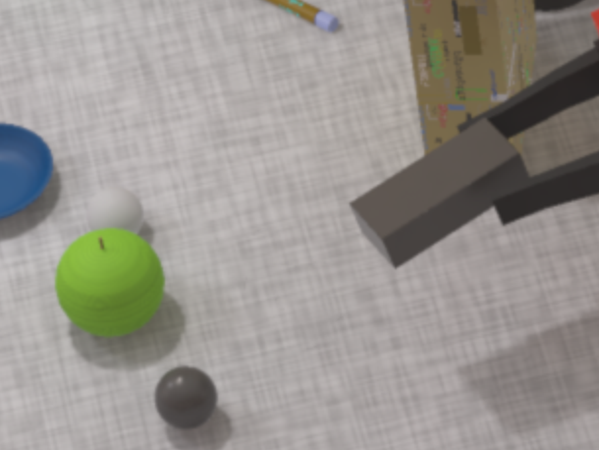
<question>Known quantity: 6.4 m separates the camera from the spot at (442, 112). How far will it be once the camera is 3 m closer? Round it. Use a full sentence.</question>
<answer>That would be 3.4 m.</answer>
